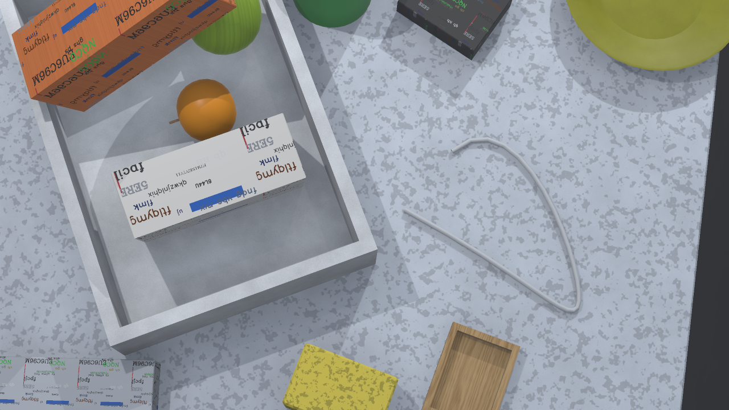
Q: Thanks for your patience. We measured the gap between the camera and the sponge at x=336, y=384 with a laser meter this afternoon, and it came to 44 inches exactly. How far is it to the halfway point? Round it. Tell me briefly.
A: That comes to 22 inches.
